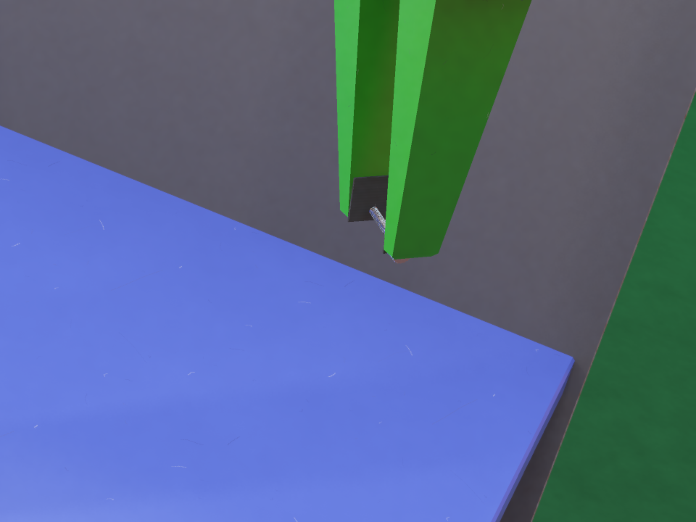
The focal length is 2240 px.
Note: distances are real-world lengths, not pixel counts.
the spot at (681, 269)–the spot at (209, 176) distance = 2.18 m.
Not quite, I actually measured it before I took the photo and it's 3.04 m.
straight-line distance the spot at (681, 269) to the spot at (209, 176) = 3.04 m.
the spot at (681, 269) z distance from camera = 4.93 m.
